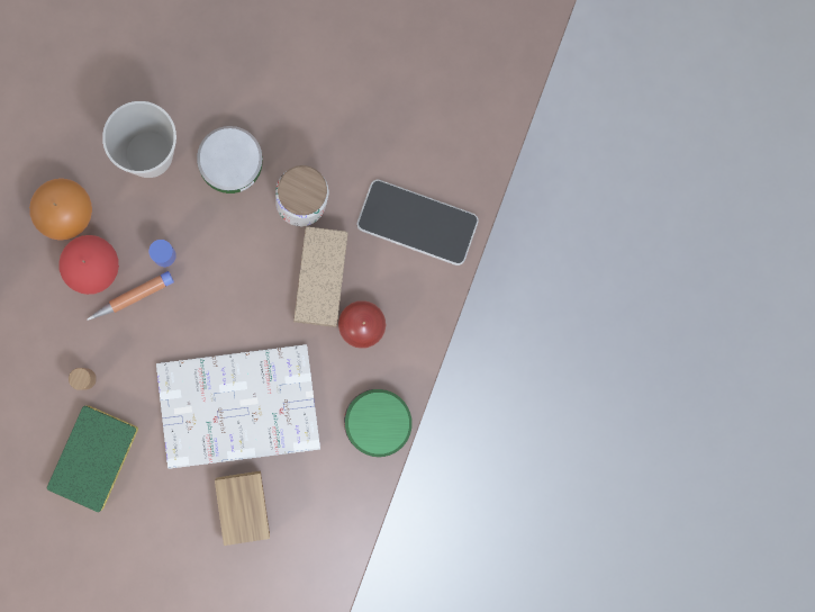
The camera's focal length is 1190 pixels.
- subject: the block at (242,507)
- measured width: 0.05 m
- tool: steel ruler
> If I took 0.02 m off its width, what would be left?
0.03 m
